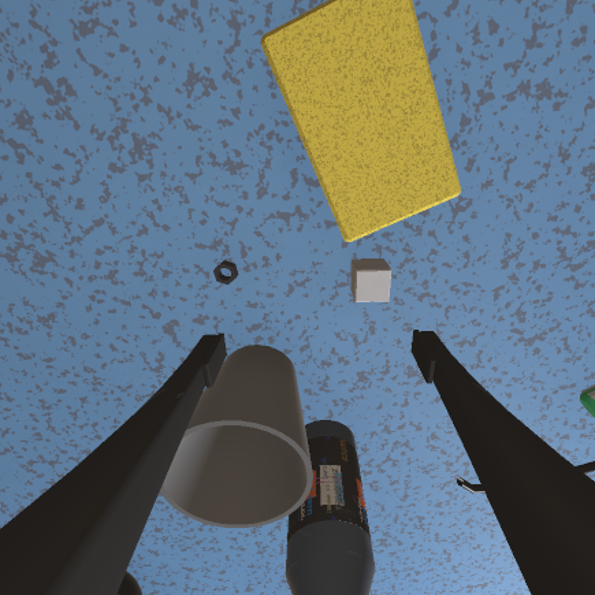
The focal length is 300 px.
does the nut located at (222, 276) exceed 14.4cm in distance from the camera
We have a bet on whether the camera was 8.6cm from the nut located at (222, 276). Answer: Yes
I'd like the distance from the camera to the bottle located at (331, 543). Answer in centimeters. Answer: 17.9
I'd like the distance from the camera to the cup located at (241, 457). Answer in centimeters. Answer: 21.1
